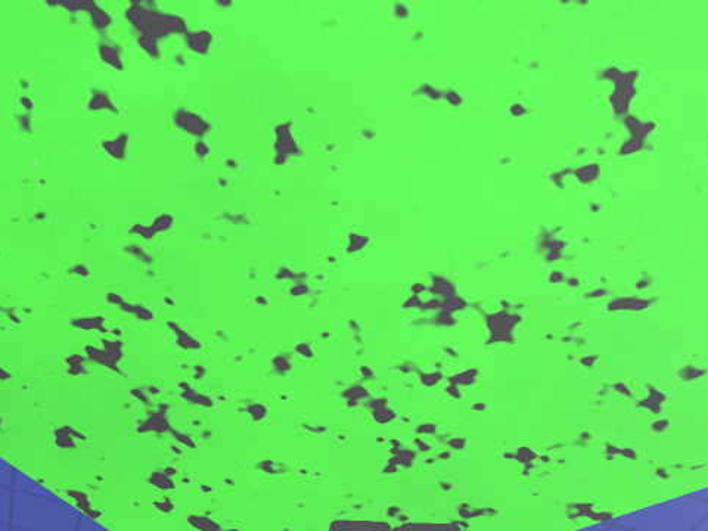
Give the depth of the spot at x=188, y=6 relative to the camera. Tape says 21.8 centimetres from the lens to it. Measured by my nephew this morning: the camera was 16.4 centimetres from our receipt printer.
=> 21.8 centimetres.
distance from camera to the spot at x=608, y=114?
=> 22 centimetres.
